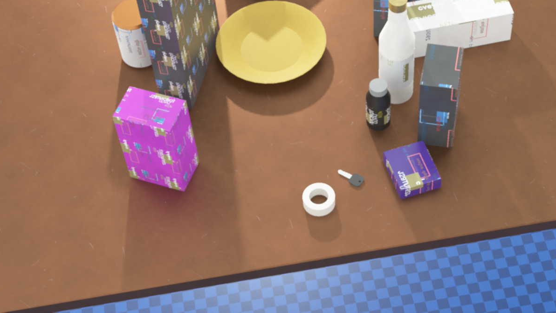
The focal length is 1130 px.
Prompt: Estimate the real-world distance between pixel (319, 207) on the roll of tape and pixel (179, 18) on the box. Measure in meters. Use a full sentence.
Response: The distance from pixel (319, 207) on the roll of tape to pixel (179, 18) on the box is 0.38 meters.

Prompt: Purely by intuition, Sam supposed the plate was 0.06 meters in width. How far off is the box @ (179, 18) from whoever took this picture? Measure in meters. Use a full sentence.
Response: Along the camera's viewing axis, the box @ (179, 18) is 1.83 meters out.

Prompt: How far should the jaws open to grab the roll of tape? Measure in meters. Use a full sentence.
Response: Measured across, the roll of tape comes to 0.05 meters.

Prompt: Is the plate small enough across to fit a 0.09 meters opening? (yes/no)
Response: no

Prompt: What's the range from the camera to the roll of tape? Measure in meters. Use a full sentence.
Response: Measured from the camera, the roll of tape is 1.83 meters away.

